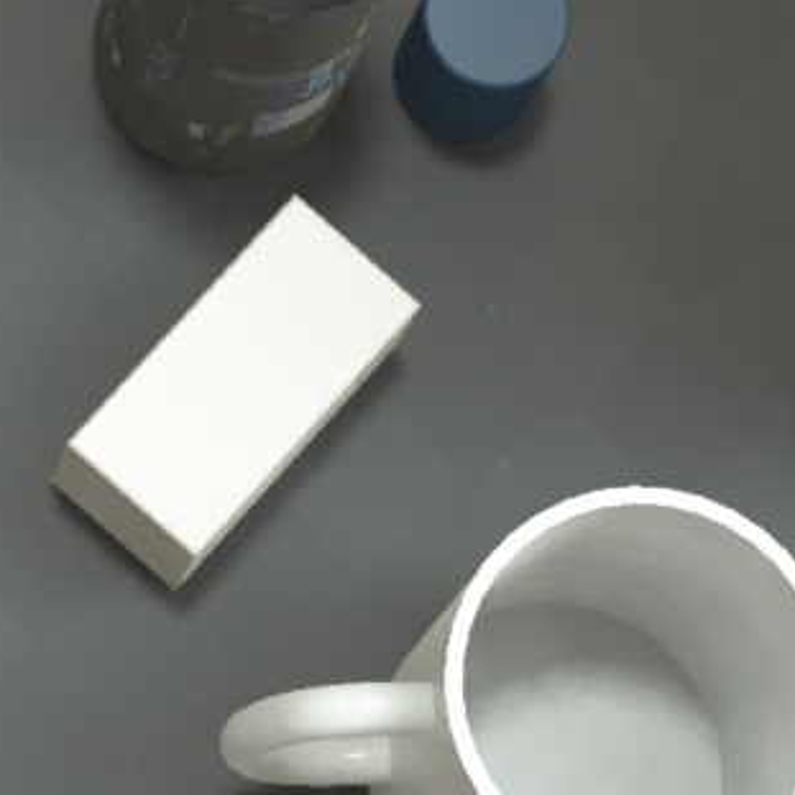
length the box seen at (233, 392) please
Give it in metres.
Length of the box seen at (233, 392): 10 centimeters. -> 0.1
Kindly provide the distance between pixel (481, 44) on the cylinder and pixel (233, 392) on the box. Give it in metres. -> 0.11
